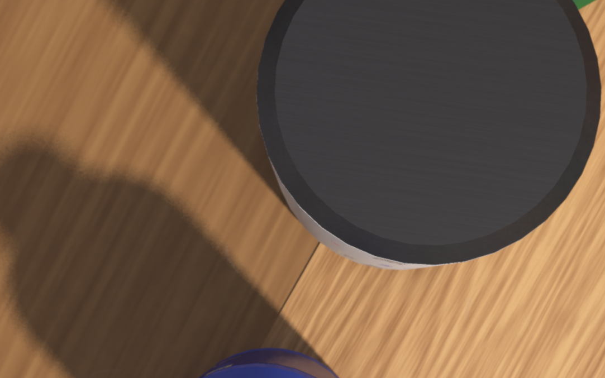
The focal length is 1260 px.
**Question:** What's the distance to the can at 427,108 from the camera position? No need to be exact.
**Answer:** about 26 centimeters

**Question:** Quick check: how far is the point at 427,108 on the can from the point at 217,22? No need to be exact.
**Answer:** about 13 centimeters

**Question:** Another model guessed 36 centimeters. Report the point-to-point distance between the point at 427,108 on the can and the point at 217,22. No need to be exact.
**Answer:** about 13 centimeters

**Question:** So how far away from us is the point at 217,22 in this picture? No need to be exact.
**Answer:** about 38 centimeters

